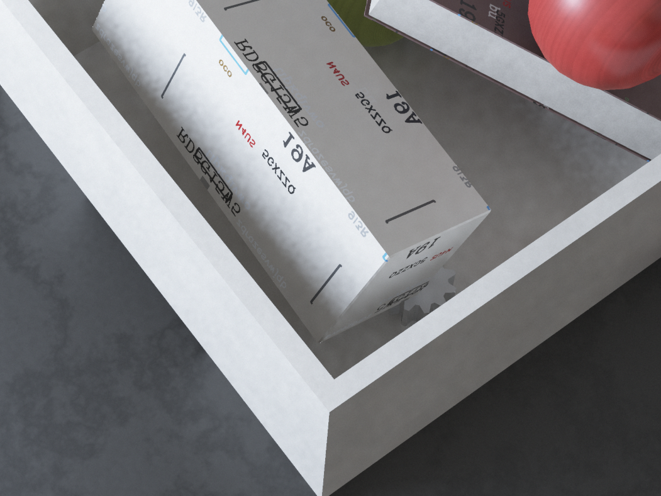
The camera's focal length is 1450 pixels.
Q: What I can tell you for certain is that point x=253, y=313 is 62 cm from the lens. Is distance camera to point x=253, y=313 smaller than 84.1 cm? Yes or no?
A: Yes
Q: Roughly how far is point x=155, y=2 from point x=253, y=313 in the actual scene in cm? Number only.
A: 17.3
